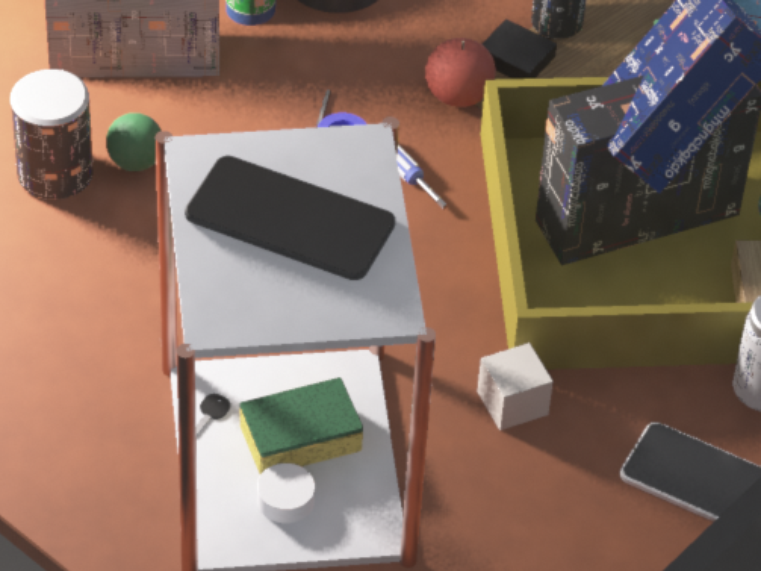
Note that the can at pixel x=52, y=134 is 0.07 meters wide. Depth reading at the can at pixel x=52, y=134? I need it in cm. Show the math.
Physical size = 7.0 cm (given)
Edge pixels: (14, 136), (89, 132)
Apparent size = sqrt((89 - 14)^2 + (136 - 132)^2) = 75 px
Focal length ≈ 2860 px
Distance = focal length * physical size / apparent size = 2860 * 7.0 / 75 = 266.9 cm
